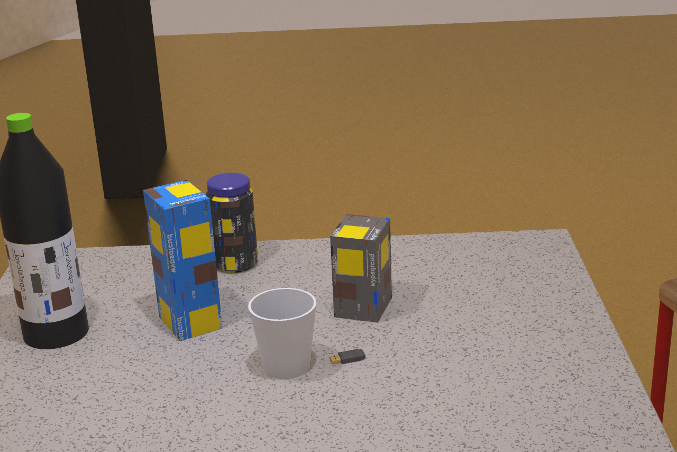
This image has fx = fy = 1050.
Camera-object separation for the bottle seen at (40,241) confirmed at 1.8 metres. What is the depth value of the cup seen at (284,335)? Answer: That's 1.72 metres.
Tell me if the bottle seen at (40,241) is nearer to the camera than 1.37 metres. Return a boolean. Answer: False
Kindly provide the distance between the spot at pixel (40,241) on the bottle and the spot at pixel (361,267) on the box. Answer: It comes to 0.56 metres.
